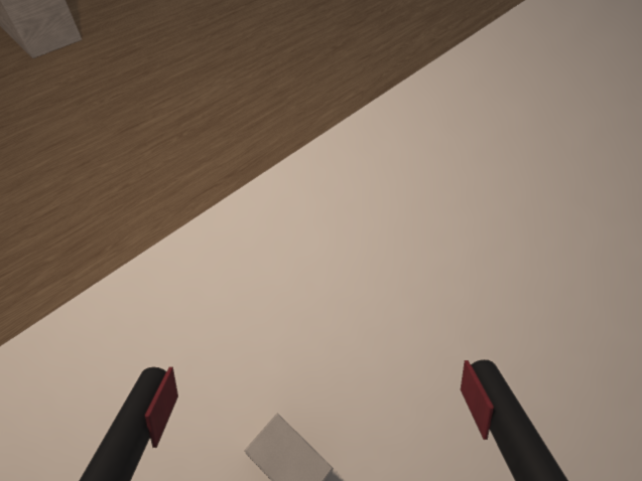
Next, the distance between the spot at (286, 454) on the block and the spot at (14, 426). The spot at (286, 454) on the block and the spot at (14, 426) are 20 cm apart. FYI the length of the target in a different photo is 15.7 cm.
20 cm
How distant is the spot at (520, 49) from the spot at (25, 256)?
approximately 143.3 cm
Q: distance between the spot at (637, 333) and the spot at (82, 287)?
approximately 134 cm
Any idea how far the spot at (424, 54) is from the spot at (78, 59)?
approximately 160.4 cm
